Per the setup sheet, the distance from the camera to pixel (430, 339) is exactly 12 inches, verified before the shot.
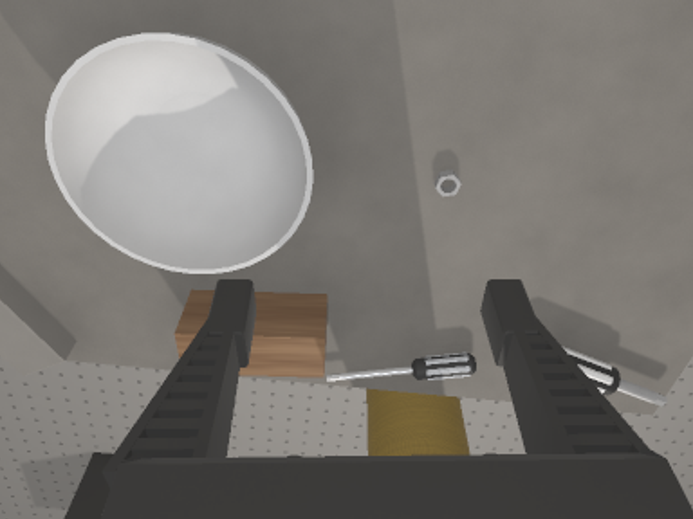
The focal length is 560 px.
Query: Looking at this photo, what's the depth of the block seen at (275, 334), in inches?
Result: ~10.3 inches
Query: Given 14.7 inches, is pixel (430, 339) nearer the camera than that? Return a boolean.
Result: true
